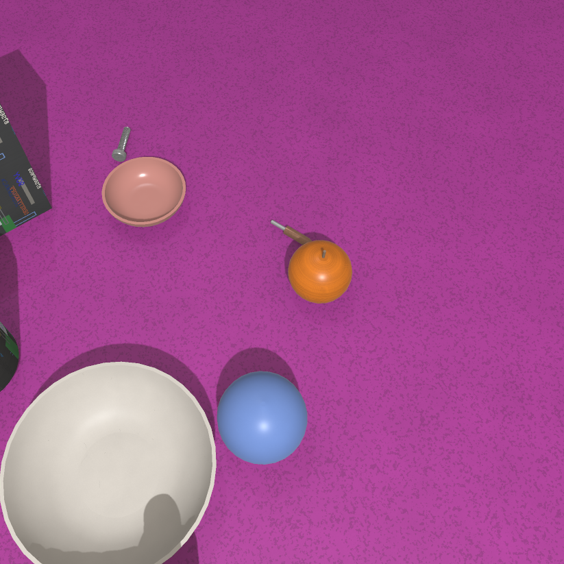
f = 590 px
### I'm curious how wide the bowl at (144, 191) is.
Around 8.6 centimeters

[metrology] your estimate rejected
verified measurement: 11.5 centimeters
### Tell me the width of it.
11.5 centimeters

